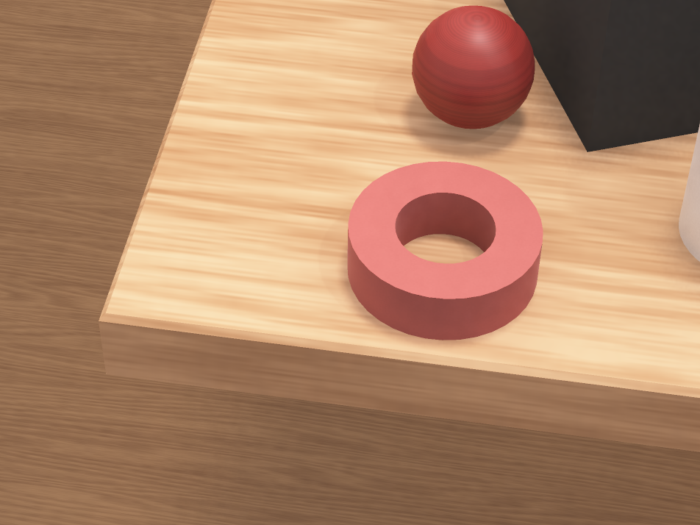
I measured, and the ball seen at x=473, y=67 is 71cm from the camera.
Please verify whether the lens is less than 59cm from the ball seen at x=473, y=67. No
